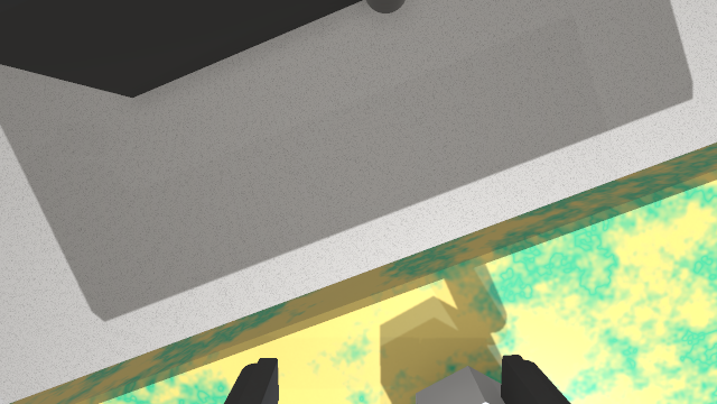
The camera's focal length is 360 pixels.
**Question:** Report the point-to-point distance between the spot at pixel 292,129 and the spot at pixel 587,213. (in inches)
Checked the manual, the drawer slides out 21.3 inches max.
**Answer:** about 28.6 inches

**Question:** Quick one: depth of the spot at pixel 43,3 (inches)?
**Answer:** about 16.8 inches

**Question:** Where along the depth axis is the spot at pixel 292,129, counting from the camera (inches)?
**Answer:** about 31 inches

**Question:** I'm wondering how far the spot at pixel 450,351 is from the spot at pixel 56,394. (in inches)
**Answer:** about 5.8 inches

